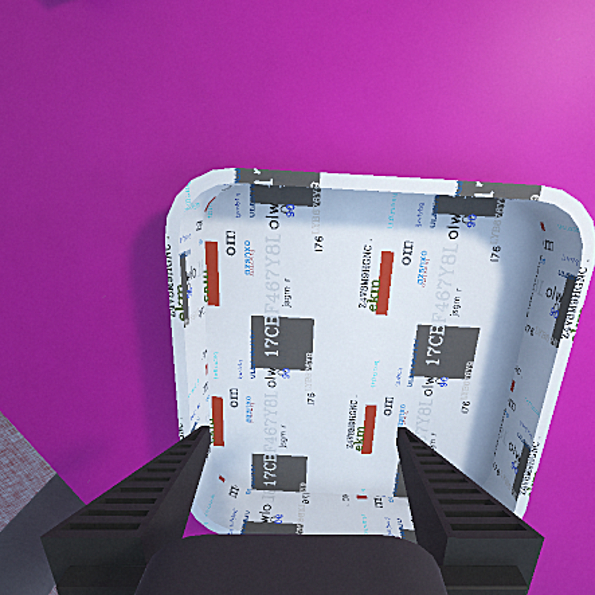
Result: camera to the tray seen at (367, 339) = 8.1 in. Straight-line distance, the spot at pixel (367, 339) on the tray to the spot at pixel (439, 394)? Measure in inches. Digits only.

2.3

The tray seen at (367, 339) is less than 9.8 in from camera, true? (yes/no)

Yes

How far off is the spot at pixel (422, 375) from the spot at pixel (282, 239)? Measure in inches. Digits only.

4.5

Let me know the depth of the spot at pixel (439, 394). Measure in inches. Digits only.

8.4

